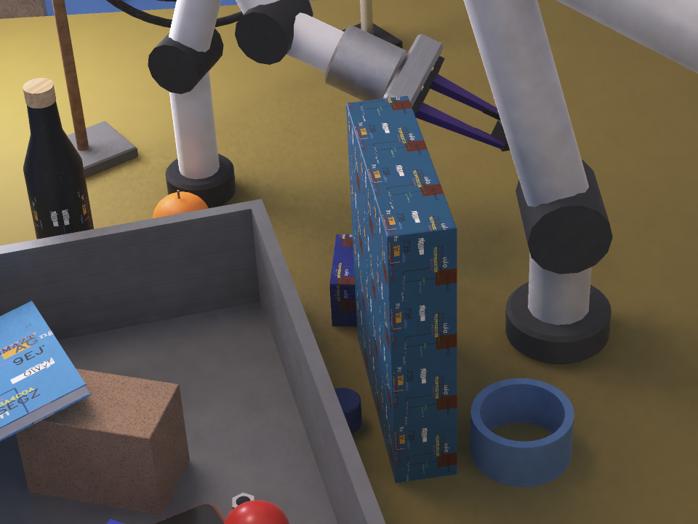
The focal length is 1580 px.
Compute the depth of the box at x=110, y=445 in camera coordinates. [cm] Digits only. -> 136
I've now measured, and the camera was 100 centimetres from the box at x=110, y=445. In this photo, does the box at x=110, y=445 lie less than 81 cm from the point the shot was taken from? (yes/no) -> no
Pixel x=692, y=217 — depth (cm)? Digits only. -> 127
